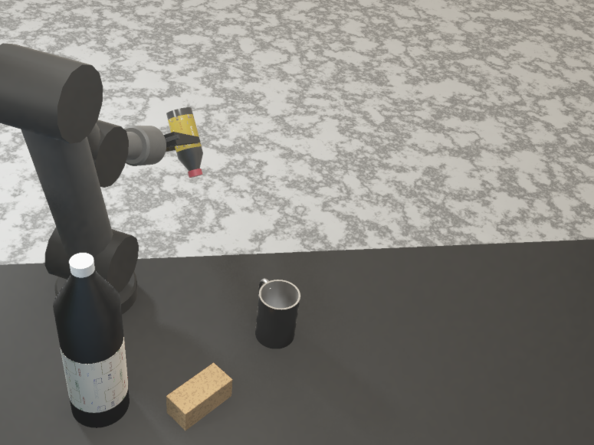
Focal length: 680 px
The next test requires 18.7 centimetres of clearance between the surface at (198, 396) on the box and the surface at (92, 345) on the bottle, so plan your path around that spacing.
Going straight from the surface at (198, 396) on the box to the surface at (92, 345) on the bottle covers 20.9 centimetres.
